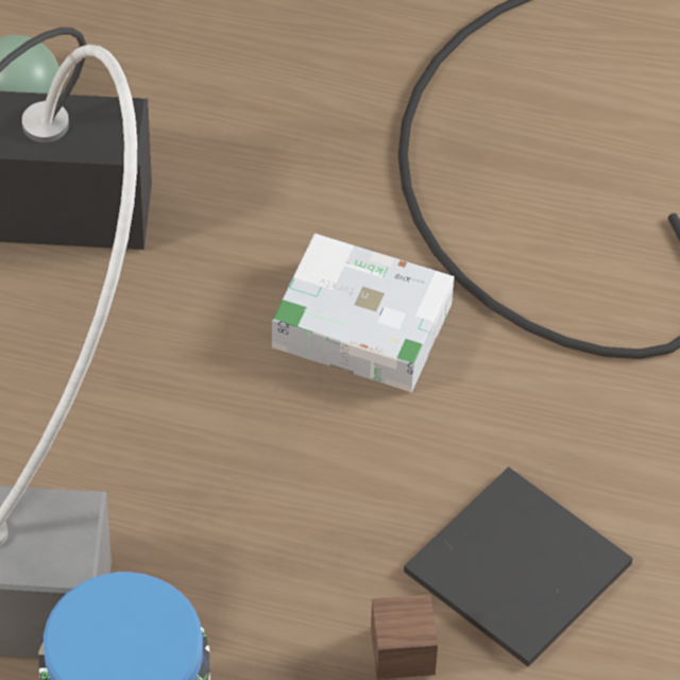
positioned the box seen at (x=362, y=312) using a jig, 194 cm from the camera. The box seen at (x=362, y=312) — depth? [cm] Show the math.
Depth = 194.0 cm (given)
There's nothing to calculate: the depth is 194.0 cm.
